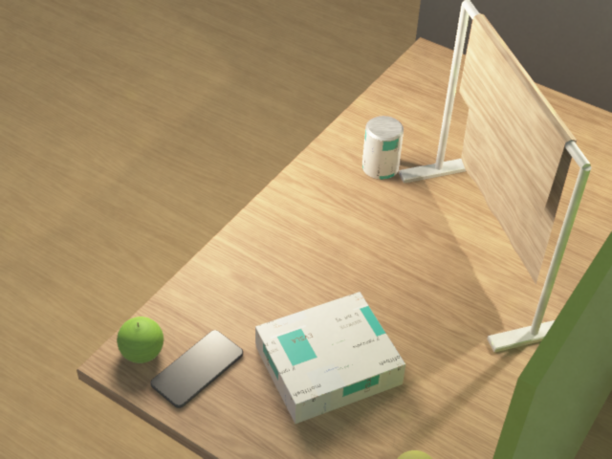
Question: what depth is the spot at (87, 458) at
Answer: about 2.22 meters

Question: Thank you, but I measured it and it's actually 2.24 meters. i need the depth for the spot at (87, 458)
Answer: 2.24 meters

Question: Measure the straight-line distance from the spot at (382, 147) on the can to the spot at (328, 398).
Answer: about 0.57 meters

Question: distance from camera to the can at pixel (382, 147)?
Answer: about 1.91 meters

